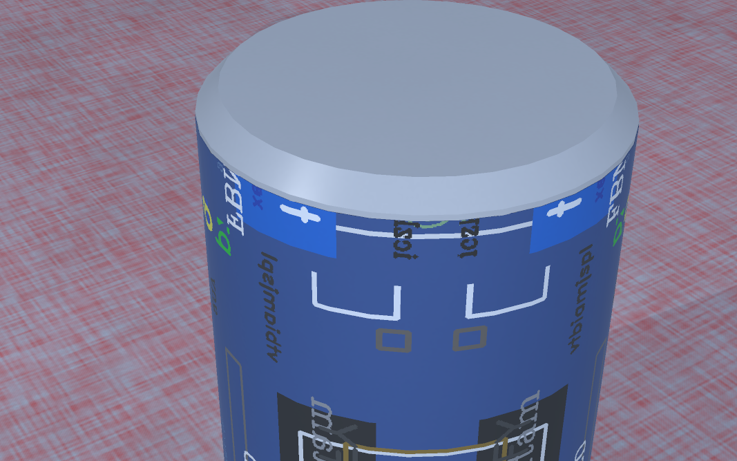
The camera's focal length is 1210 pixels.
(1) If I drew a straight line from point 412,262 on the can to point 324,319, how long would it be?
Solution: approx. 0.7in
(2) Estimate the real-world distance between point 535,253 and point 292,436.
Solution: approx. 2.1in
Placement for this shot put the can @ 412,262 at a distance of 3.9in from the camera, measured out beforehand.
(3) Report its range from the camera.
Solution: 3.9in
